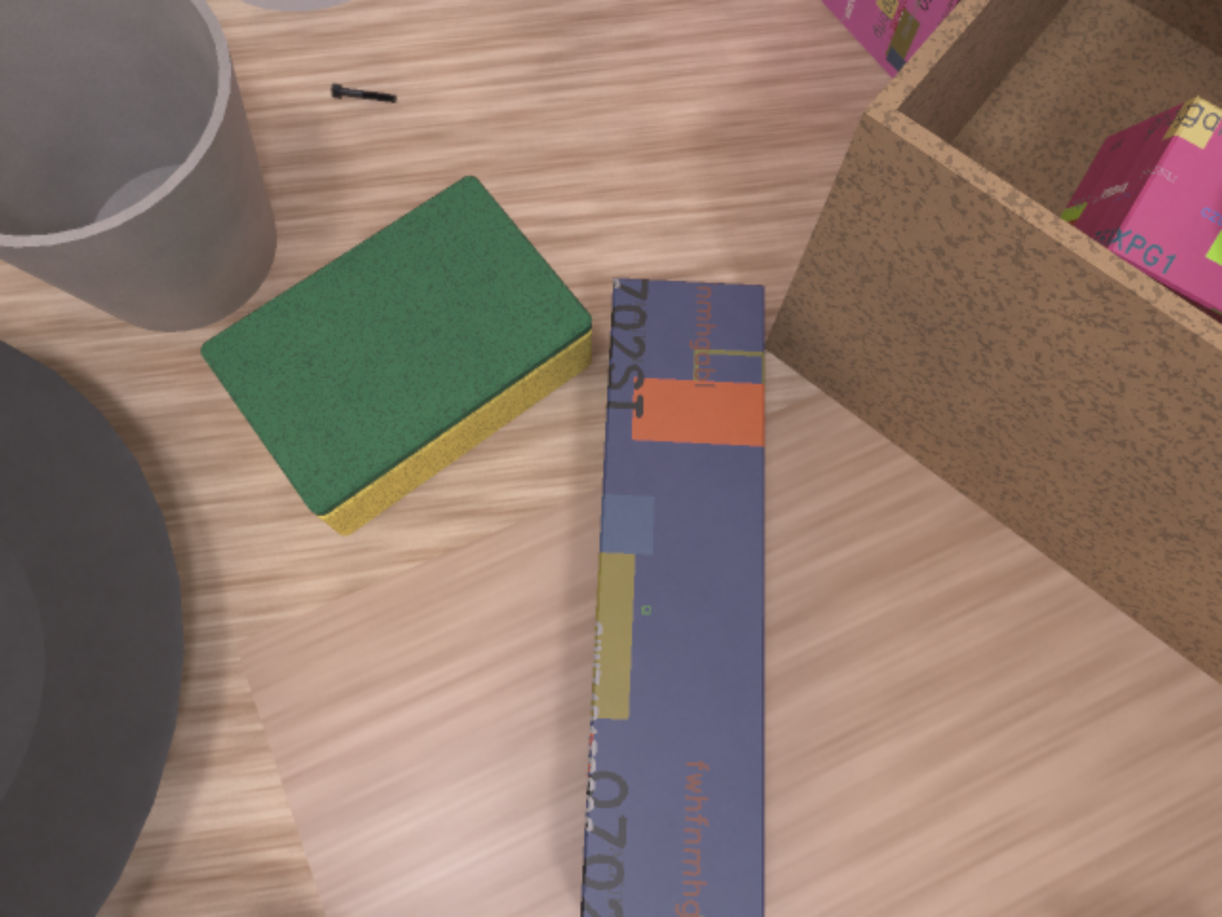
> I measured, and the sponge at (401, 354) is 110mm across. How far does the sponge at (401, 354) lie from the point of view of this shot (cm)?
Around 31.3 centimetres
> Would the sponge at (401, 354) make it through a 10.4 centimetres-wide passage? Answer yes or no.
No
